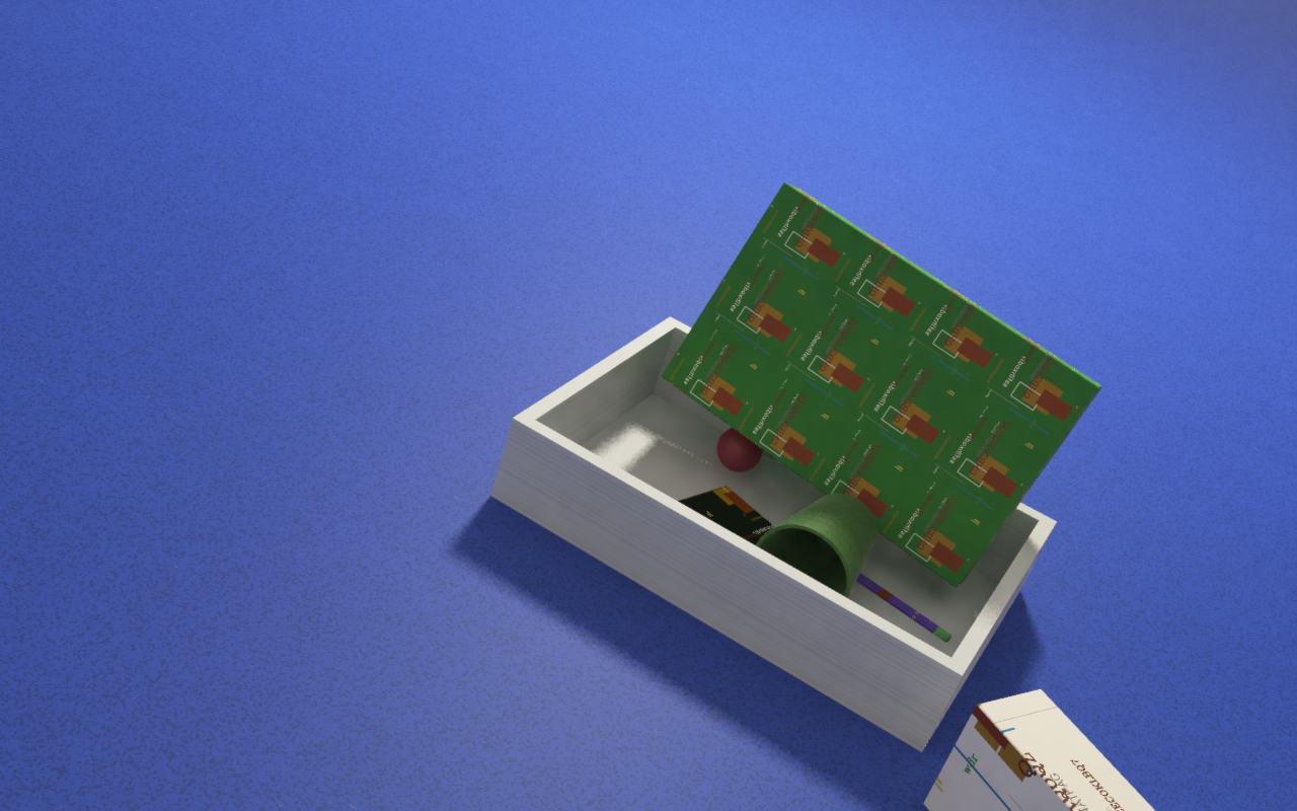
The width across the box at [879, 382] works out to 19.4 centimetres.
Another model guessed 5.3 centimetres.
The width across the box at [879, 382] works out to 19.4 centimetres.
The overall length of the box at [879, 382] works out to 30.1 centimetres.
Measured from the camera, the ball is 127.6 centimetres away.
